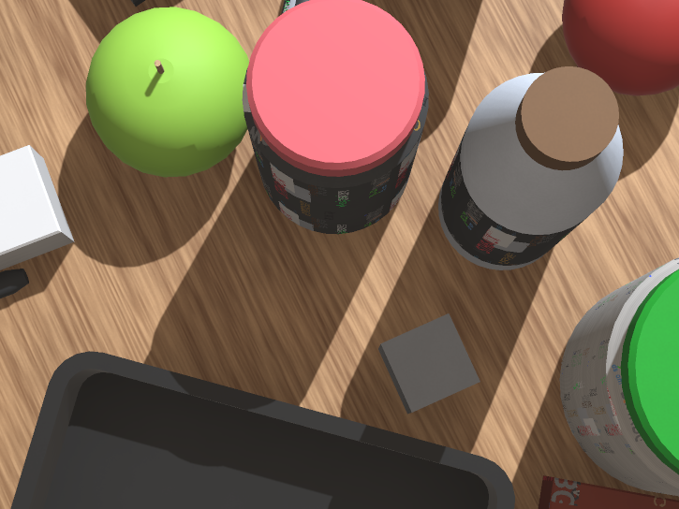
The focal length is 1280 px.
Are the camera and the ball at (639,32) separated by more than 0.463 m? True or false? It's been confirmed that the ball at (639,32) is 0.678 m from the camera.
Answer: True.
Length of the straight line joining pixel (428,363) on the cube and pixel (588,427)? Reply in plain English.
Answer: I get 0.091 m.
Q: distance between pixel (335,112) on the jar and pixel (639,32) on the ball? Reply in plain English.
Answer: It comes to 0.197 m.
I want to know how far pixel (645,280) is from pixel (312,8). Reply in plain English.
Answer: It comes to 0.203 m.
